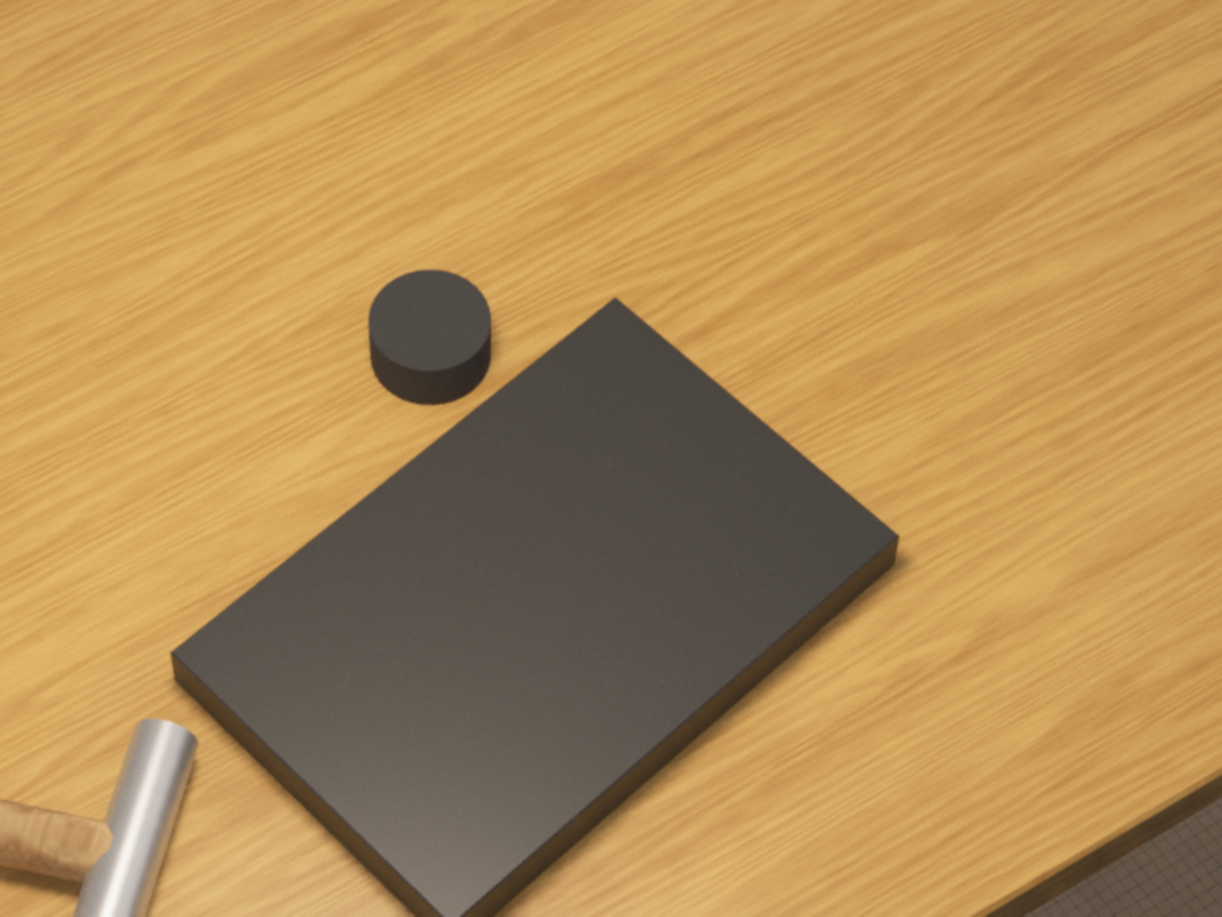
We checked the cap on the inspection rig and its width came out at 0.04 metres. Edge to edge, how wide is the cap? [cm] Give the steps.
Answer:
True size: about 4.0 cm (from the question)
No estimate is needed, so the answer is 4.0 cm.
